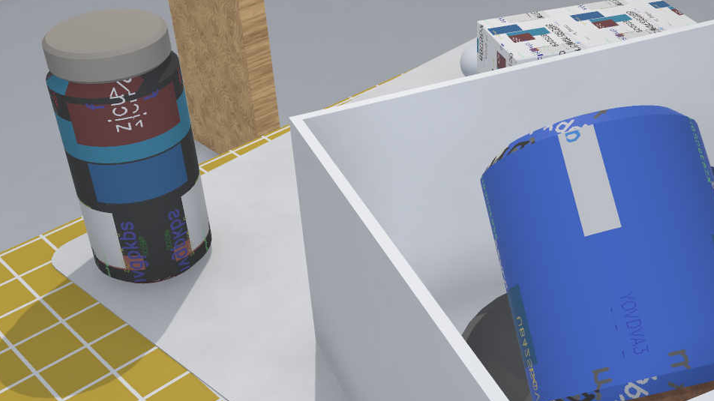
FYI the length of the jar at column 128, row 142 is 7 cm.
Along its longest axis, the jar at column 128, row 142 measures 7 cm.
